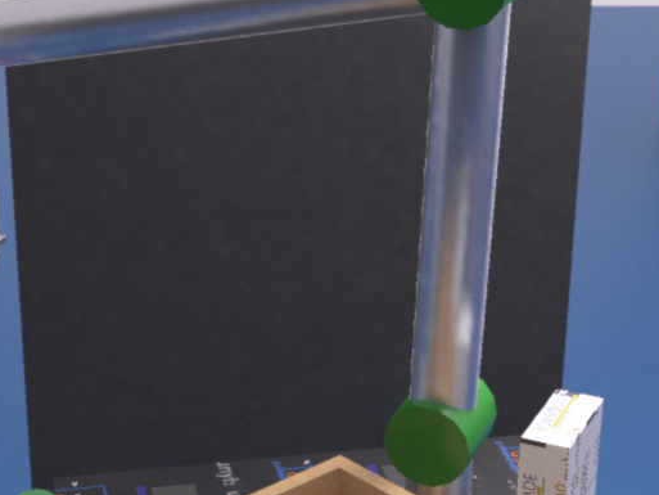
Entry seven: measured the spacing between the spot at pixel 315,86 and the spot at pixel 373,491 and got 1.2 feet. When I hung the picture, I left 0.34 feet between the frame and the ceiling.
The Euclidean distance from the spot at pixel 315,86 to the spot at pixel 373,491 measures 1.2 feet.
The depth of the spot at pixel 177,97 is 4.3 feet.
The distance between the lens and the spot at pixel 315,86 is 4.3 feet.
